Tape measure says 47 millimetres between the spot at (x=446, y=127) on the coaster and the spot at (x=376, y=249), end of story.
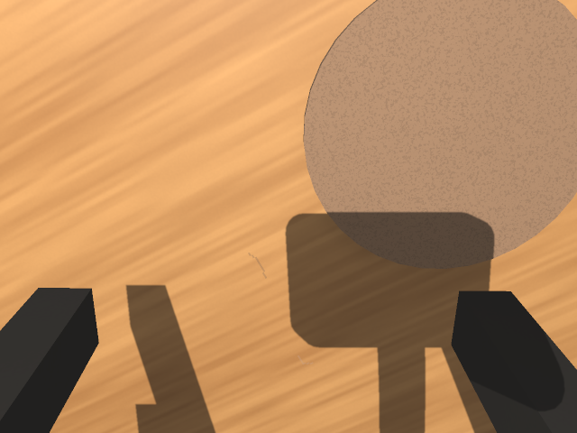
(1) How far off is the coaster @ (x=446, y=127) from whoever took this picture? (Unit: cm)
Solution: 16.7 cm from the camera.
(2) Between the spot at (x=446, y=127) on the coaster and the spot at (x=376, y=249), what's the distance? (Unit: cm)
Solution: I'll go with the given 4.7 cm.
